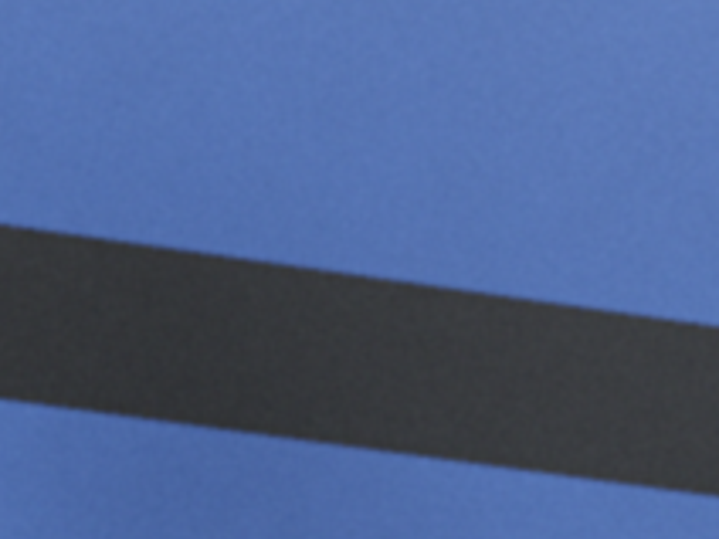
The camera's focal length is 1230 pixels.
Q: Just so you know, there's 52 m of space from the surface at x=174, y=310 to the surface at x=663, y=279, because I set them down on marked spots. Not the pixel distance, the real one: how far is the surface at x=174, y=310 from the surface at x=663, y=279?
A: 52 m can't be right. It looks like about 52 millimeters.
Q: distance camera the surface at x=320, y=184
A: It's about 131 millimeters away.
